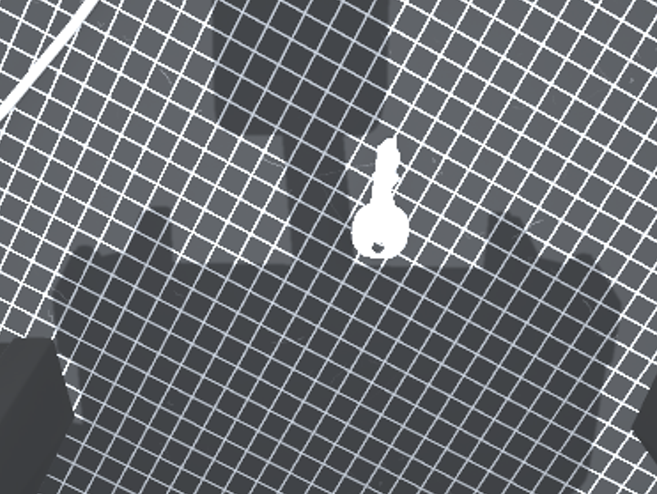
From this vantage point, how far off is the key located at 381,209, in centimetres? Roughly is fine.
16
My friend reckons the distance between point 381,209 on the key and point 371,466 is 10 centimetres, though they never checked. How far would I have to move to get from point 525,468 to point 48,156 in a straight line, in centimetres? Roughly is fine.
20
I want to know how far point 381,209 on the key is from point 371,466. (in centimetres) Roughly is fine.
9
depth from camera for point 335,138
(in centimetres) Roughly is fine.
16
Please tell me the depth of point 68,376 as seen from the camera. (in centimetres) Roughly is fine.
17
